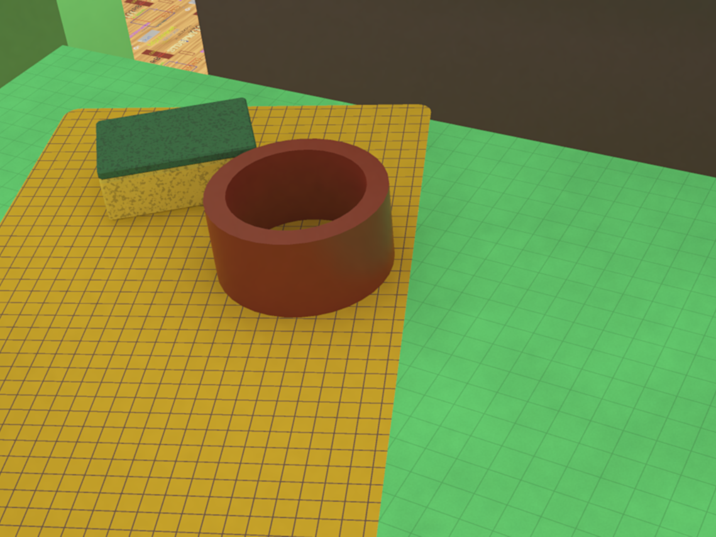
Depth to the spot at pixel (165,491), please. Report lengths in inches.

20.9

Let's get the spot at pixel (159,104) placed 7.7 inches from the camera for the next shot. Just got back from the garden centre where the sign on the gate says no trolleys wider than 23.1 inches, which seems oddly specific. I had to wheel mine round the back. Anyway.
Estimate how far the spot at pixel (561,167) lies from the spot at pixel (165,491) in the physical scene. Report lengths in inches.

12.5

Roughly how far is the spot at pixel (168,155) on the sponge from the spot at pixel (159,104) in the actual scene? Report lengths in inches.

5.3

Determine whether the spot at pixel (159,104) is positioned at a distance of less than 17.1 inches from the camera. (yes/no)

no

